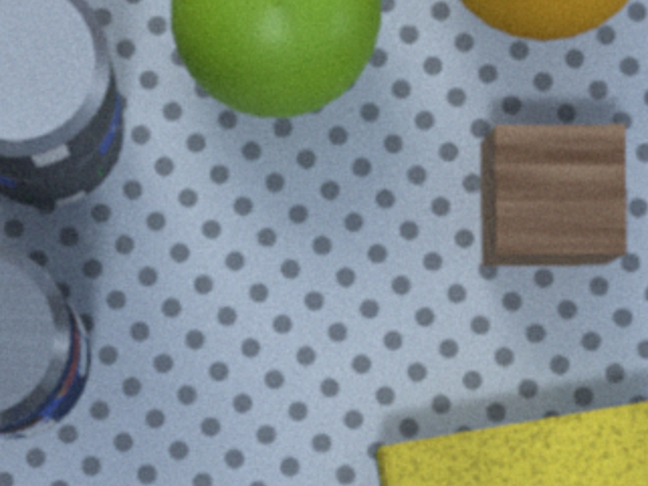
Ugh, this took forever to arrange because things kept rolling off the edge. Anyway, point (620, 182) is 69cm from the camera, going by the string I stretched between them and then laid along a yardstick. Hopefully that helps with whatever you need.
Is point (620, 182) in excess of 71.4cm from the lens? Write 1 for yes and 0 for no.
0

